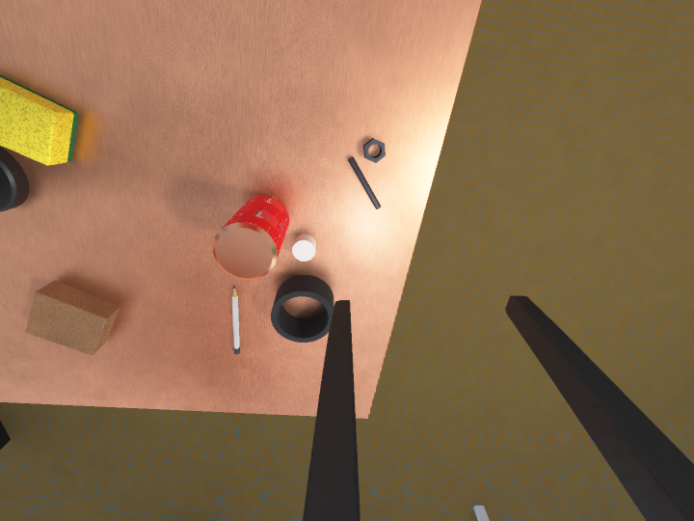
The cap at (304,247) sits 41 centimeters from the camera.
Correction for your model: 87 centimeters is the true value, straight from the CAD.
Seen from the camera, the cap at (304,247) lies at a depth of 87 centimeters.
